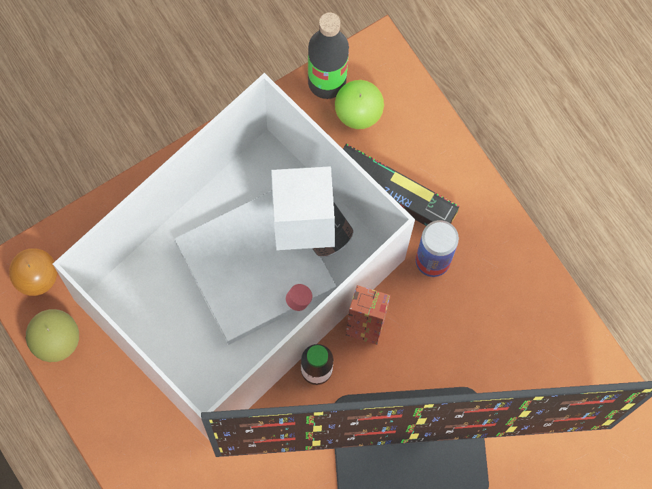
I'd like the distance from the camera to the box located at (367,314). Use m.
2.21 meters
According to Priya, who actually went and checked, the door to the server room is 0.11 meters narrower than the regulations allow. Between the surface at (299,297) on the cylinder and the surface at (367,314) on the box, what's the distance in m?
0.16 meters
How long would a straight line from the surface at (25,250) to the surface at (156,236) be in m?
0.2 meters
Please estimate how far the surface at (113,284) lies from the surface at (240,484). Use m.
0.36 meters
